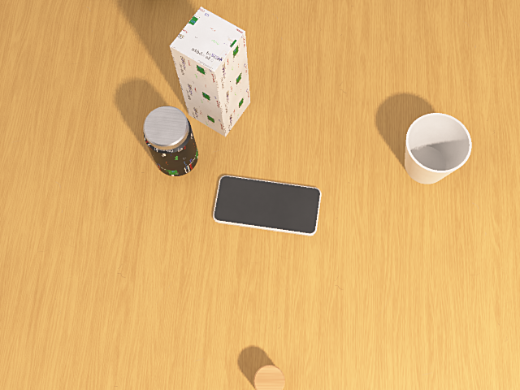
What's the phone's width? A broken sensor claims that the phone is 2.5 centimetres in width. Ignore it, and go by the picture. 7.4 centimetres.
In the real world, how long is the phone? 15.1 centimetres.
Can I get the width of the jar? 6.4 centimetres.
